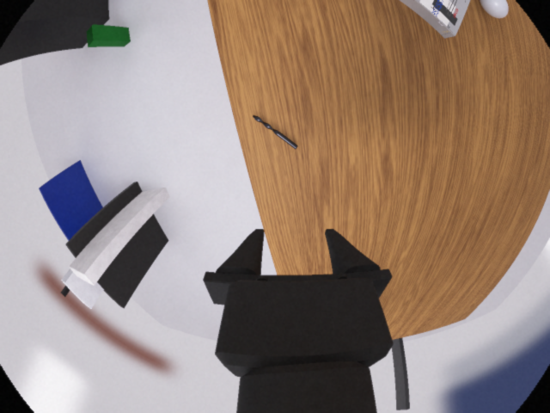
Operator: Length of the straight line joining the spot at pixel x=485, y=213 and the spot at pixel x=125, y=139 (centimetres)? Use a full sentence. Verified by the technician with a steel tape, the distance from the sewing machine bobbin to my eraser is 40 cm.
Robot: Measured point to point, the spot at pixel x=485, y=213 and the spot at pixel x=125, y=139 are 199.5 cm apart.
